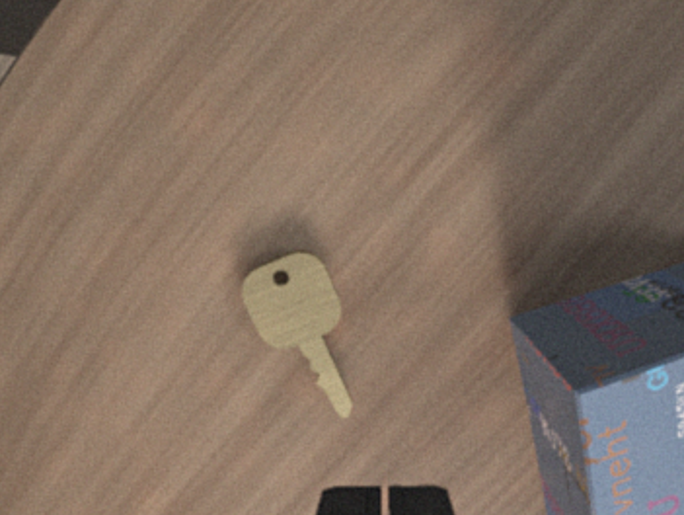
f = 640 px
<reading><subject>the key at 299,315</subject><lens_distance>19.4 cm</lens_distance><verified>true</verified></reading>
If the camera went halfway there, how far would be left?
9.7 cm.
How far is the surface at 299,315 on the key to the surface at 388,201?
4.4 cm.
